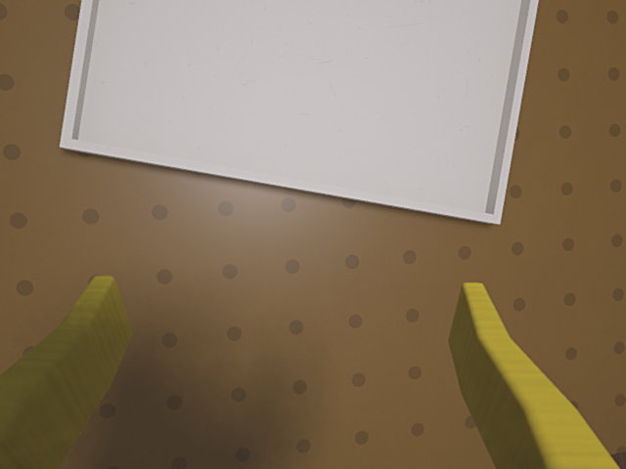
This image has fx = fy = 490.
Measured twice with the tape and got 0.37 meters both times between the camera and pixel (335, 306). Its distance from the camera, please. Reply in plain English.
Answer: Seen from the camera, pixel (335, 306) lies at a depth of 0.37 meters.
